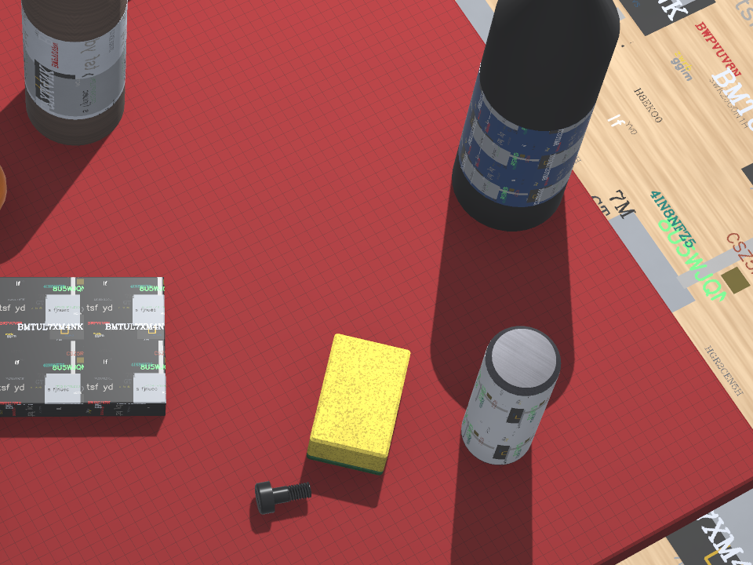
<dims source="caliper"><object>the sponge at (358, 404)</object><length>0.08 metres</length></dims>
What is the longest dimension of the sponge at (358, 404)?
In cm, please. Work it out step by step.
Actual size = 8.0 cm, as given
There's nothing to calculate: the length is 8.0 cm.
